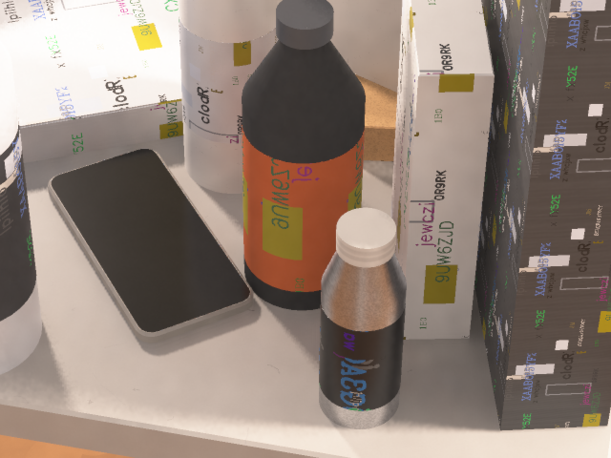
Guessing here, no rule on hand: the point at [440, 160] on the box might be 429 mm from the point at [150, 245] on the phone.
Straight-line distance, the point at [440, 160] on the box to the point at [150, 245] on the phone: 212 mm.
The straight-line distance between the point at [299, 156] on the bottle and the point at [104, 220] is 169 mm.
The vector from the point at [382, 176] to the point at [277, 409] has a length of 199 mm.
